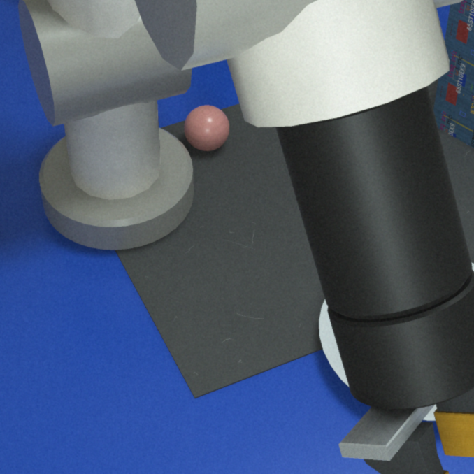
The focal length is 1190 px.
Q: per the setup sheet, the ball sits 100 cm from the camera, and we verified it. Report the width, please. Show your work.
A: Depth = 100.0 cm (as stated)
Opposite edges: (184, 128), (228, 128)
Apparent span = 228 - 184 = 44 px
Physical span = depth × apparent span / focal length = 100.0 × 44 / 1190 = 3.7 cm
